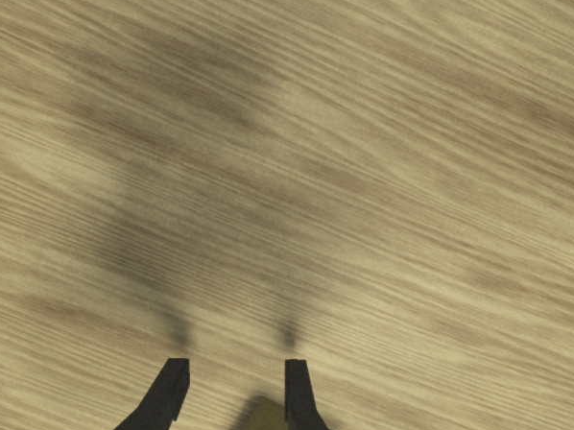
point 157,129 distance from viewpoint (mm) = 158
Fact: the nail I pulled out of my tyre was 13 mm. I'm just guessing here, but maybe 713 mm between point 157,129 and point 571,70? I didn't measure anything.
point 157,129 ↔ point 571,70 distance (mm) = 156
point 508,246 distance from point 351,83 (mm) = 90
